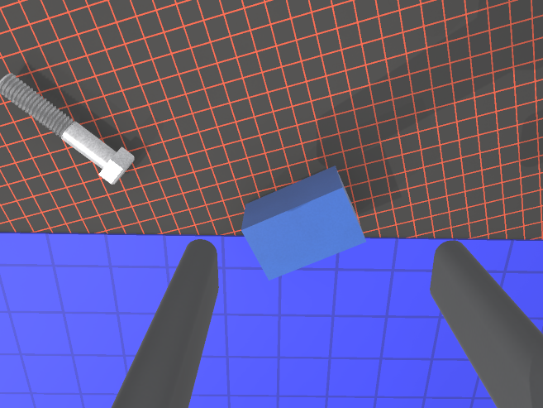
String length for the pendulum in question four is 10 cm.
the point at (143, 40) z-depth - 19 cm
